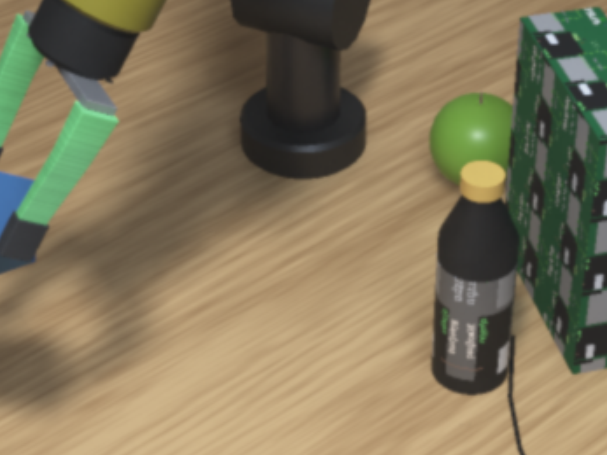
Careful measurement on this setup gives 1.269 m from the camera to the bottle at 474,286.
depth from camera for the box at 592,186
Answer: 1.243 m.
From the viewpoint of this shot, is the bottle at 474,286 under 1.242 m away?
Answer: No.
